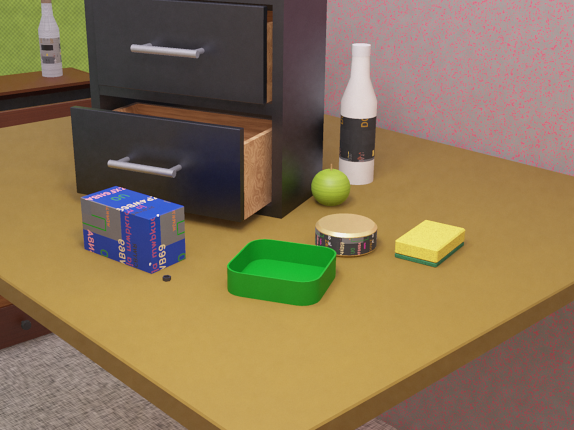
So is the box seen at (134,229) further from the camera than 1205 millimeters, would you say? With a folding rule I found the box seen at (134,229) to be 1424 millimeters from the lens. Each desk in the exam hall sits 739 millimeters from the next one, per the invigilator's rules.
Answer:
yes
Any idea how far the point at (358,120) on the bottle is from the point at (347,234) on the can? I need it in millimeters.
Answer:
435 millimeters
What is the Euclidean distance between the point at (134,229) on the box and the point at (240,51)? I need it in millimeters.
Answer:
412 millimeters
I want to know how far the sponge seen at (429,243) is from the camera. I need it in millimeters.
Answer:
1484 millimeters
